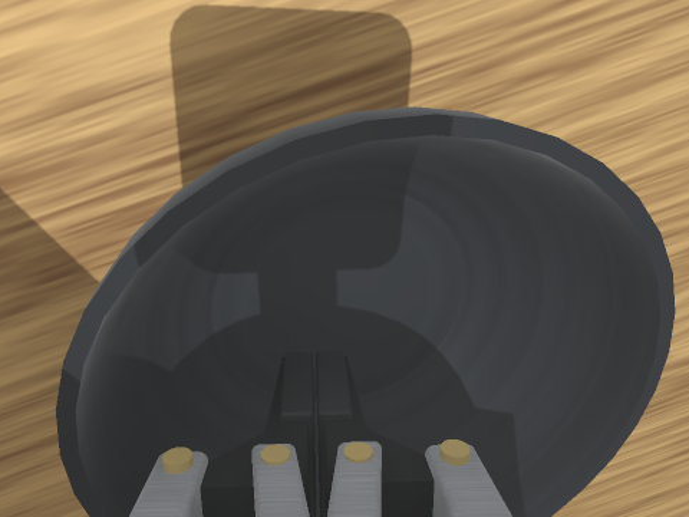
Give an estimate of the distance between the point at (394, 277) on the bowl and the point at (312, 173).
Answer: 3.8 cm.
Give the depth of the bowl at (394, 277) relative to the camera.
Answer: 14.3 cm.
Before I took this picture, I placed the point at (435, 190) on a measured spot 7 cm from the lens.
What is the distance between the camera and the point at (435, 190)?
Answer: 7 cm.
